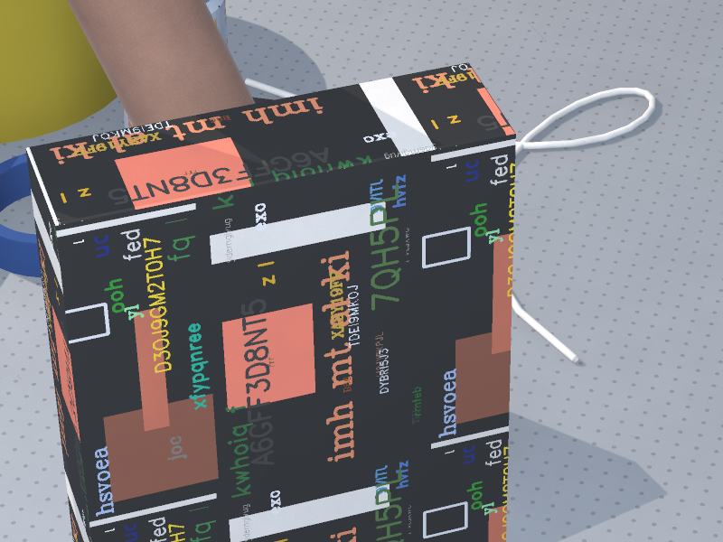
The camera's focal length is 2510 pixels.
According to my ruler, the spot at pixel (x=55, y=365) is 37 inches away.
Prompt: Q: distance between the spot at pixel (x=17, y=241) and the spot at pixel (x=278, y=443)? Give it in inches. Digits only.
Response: 12.8

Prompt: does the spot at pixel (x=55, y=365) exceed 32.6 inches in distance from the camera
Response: Yes

